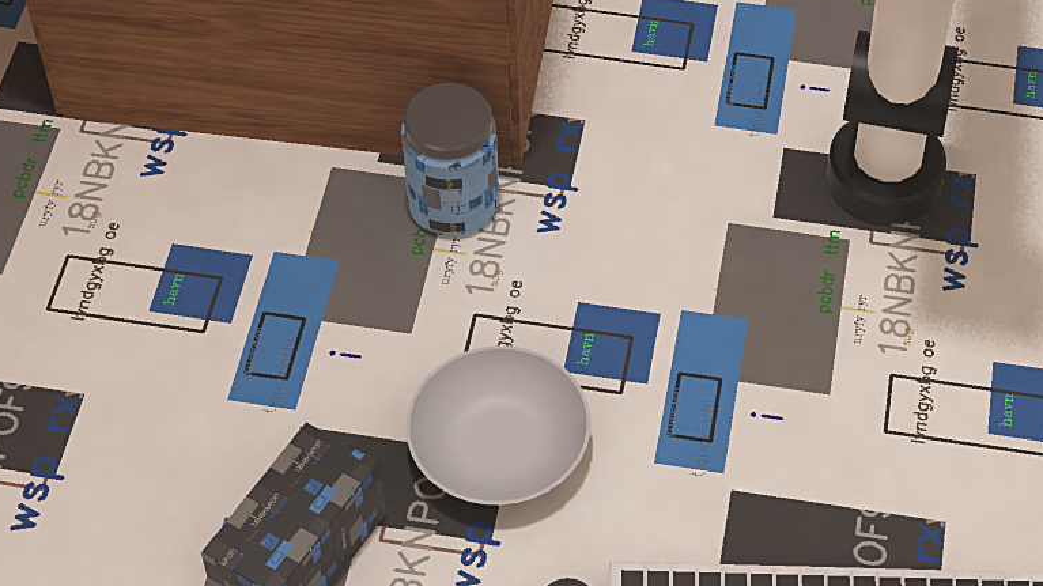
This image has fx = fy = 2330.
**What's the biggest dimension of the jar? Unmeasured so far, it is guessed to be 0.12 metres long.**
0.13 metres

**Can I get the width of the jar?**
0.07 metres

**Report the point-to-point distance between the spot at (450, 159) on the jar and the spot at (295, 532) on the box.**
0.33 metres

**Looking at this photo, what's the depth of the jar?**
1.83 metres

